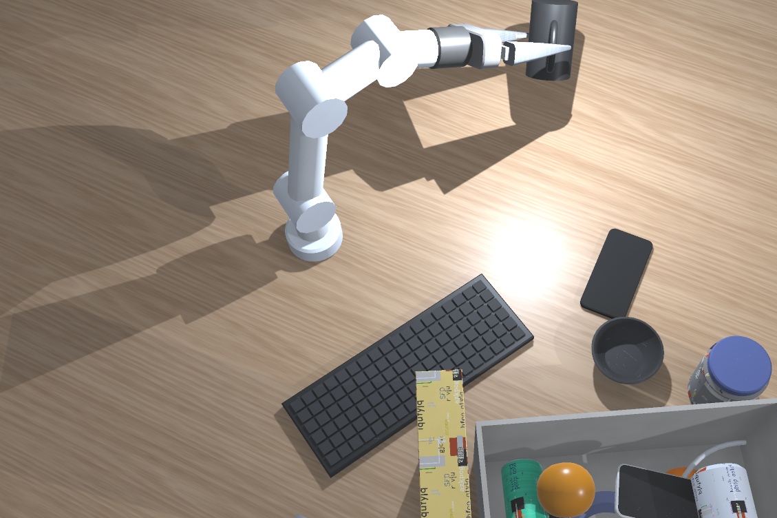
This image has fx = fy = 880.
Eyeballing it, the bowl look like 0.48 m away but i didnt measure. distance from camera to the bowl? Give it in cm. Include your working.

Real span ≈ 10.2 cm
Endpoints: (592, 350), (663, 350)
Span in the image = 663 − 592 = 71 px
Distance from the camera = focal length × real span ÷ span in the image = 880 × 10.2 ÷ 71 = 126.4 cm
